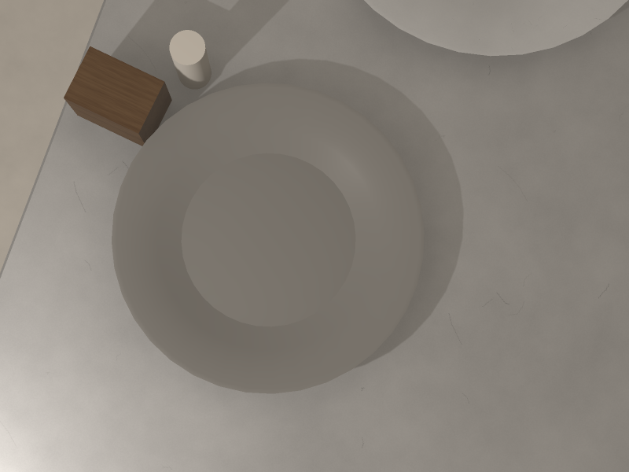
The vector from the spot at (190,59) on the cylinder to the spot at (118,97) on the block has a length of 0.054 metres.
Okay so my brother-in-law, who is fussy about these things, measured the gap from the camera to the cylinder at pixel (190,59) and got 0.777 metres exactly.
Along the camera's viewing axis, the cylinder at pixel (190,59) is 0.777 metres out.
